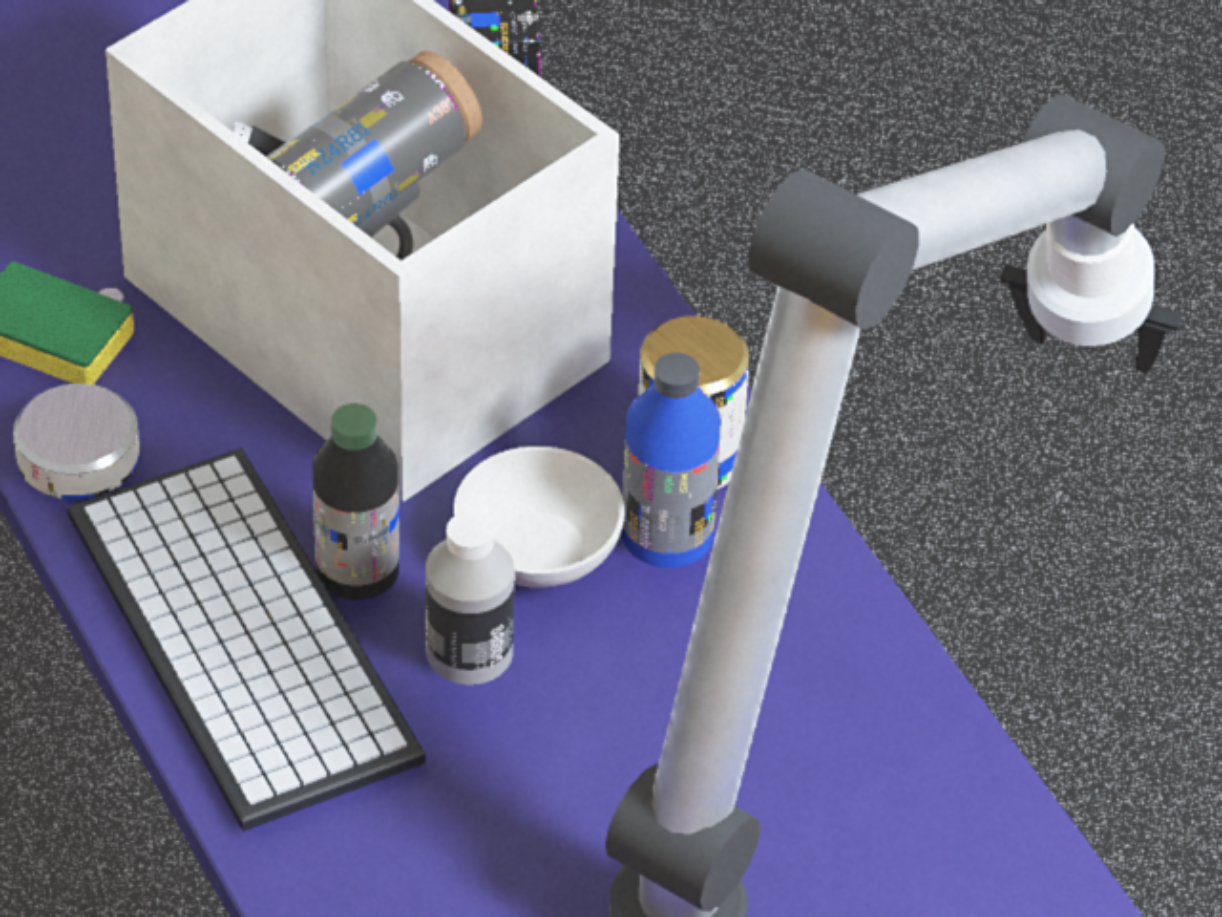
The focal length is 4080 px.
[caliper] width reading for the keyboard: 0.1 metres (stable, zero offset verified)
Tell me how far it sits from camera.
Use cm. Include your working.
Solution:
Real size ≈ 10.0 cm (your figure)
Opposite edges: (162, 681), (325, 591)
Size in pixels = √((325 − 162)² + (681 − 591)²) = 186 px
Distance from the camera = focal length × real size ÷ size in pixels = 4080 × 10.0 ÷ 186 = 219.4 cm
